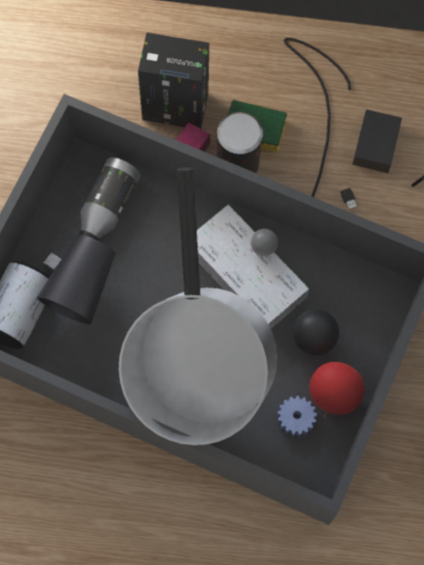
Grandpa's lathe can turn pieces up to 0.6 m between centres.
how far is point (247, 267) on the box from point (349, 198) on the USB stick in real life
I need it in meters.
0.2
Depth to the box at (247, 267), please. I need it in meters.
1.9
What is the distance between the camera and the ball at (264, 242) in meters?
1.9
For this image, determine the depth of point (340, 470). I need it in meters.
1.9
